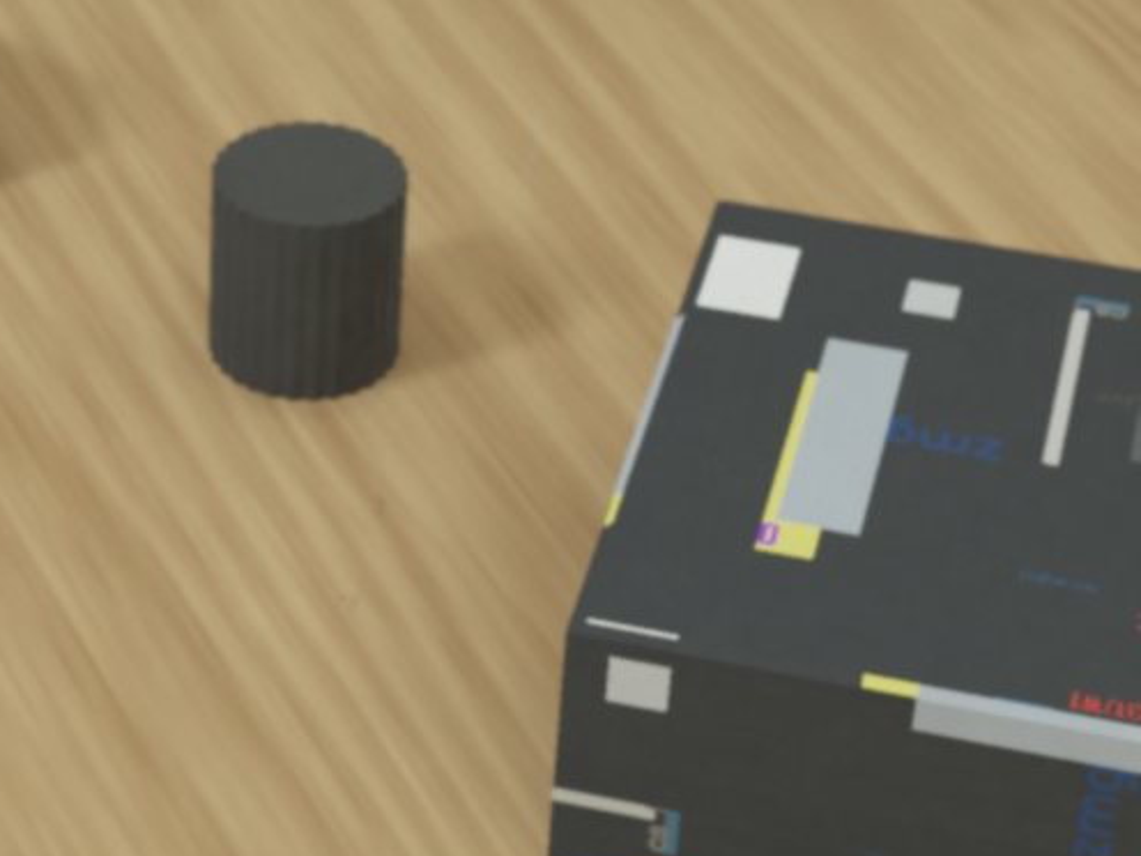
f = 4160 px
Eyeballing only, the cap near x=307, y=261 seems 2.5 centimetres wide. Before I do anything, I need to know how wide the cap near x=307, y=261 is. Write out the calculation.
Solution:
Depth ≈ 40.2 cm
Opposite edges: (210, 256), (403, 266)
Apparent span = √((403 - 210)² + (266 - 256)²) = 193 px
Actual span = depth · apparent span / focal length = 40.2 · 193 / 4160 = 1.9 cm
